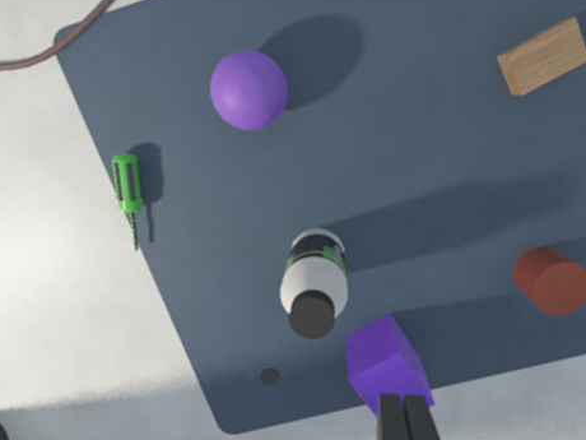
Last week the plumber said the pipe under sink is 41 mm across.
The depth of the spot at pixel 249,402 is 449 mm.
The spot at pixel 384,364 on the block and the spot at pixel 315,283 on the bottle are 106 mm apart.
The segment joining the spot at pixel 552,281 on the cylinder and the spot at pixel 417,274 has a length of 110 mm.
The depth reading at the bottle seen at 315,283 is 298 mm.
